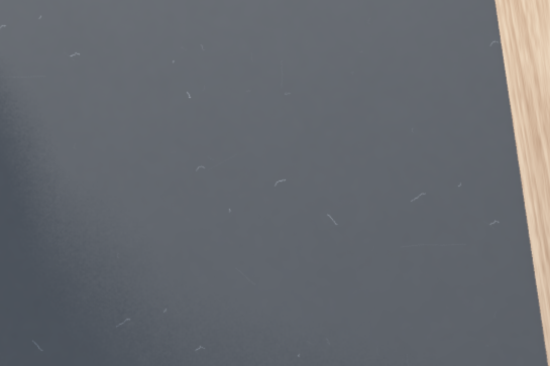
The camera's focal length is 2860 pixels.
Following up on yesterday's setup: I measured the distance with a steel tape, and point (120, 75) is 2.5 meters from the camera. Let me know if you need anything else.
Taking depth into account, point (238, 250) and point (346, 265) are 0.09 meters apart.
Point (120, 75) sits 2.5 meters from the camera.
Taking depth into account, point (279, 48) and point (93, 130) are 0.18 meters apart.
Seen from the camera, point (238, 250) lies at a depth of 2.49 meters.
